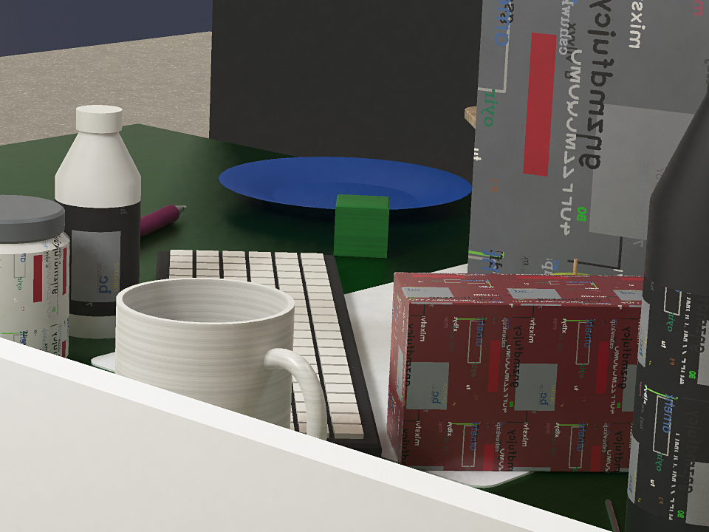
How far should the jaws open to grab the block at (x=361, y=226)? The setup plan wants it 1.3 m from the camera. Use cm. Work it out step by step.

Distance from the camera ≈ 169.9 cm
Edges: (334, 225), (387, 227)
Apparent size = √((387 − 334)² + (227 − 225)²) = 53 px
Focal length ≈ 2260 px
True size = distance from the camera × apparent size ÷ focal length = 169.9 × 53 ÷ 2260 = 4.0 cm
